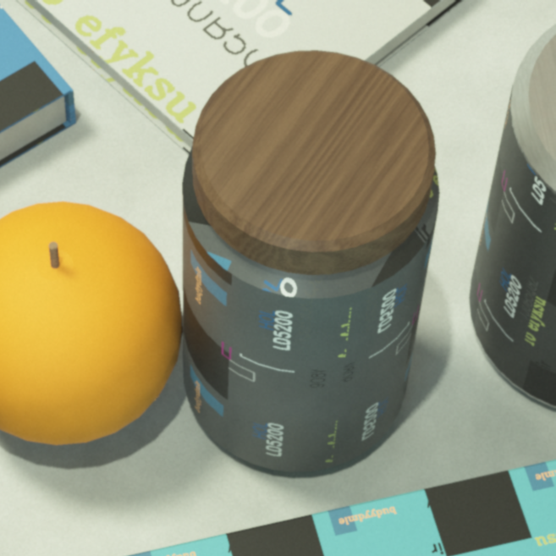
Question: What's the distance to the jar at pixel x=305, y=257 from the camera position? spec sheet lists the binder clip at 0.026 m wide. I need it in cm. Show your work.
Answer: Real span ~ 6.4 cm
Edges: (183, 261), (428, 261)
Span in pixels = 428 - 183 = 245 px
Focal length ~ 2250 px
Depth = focal length * real span / span in pixels = 2250 * 6.4 / 245 = 58.8 cm
